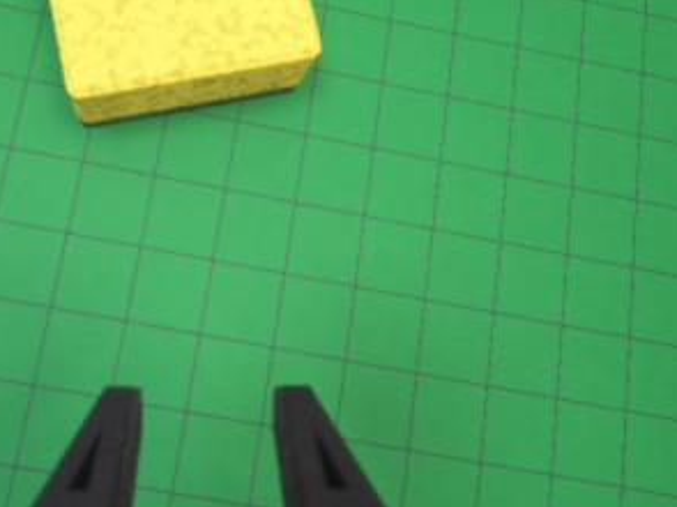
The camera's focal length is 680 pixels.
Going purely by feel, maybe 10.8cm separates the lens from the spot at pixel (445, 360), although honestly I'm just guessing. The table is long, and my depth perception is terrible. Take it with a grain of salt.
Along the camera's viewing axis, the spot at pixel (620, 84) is 24.5cm out.
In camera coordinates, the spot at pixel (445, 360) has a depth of 21.9cm.
